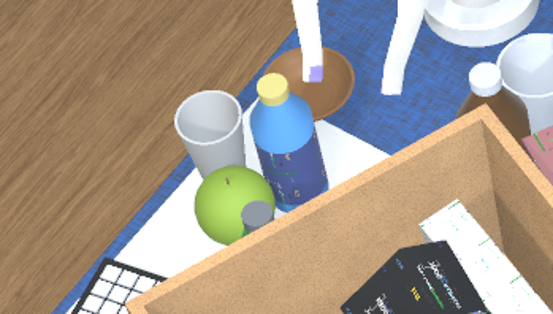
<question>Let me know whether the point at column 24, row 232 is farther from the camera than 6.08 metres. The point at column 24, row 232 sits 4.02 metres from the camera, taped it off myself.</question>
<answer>No</answer>
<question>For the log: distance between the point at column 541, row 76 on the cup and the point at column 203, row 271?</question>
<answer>0.49 metres</answer>
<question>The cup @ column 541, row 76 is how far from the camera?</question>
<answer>2.99 metres</answer>
